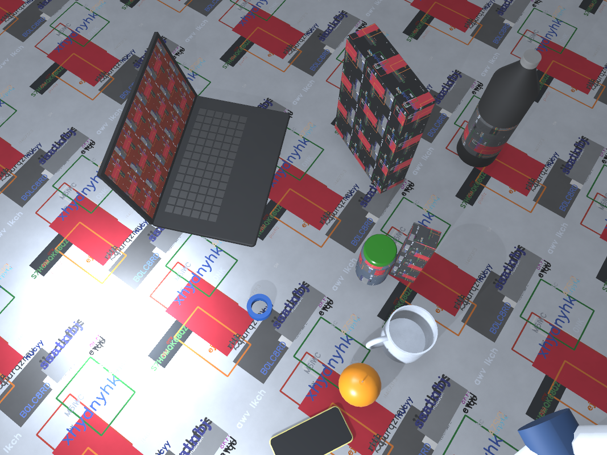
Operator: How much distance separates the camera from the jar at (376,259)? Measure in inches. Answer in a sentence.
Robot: It's roughly 40.4 inches from the lens.
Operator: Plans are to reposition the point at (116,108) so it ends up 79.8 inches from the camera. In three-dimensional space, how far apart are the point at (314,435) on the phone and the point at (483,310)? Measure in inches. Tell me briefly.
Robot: Just about 16 inches.
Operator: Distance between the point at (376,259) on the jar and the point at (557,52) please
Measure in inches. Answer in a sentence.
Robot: That's roughly 29.8 inches.
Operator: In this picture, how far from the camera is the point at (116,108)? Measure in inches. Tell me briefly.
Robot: About 50.6 inches from the camera.
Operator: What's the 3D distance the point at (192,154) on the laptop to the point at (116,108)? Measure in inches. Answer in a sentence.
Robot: It comes to 8.9 inches.
